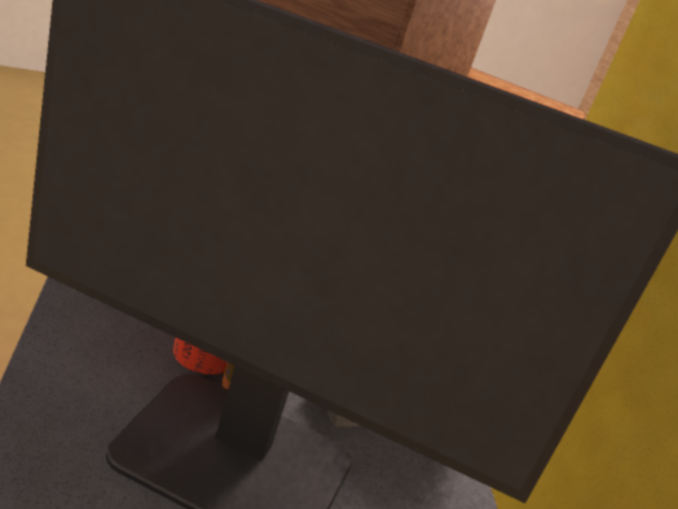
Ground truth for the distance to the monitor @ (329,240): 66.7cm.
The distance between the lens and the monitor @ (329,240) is 66.7cm.
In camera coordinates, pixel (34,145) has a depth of 304.9cm.
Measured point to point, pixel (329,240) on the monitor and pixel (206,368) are 30.8cm apart.
